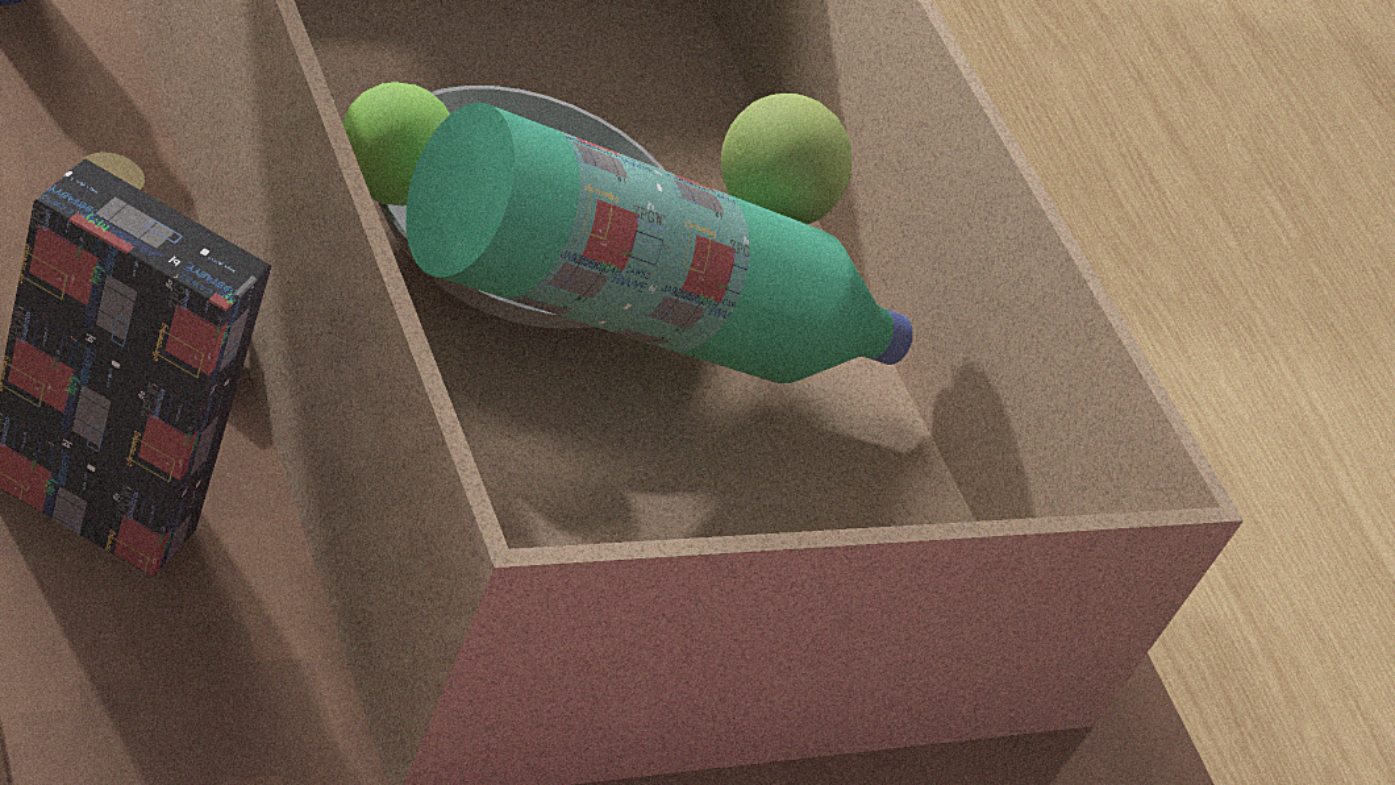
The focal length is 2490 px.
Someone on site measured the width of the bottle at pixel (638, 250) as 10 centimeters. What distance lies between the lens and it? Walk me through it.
True size = 10.0 cm (your figure)
Opposite edges: (632, 337), (691, 180)
Apparent size = sqrt((691 - 632)**2 + (337 - 180)**2) = 168 px
Distance = focal length * true size / apparent size = 2490 * 10.0 / 168 = 148.2 cm
